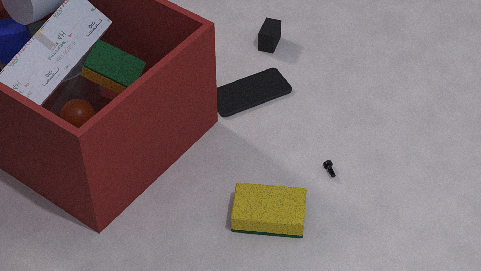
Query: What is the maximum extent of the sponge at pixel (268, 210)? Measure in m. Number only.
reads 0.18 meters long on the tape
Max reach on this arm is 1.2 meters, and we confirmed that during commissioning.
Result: 0.18
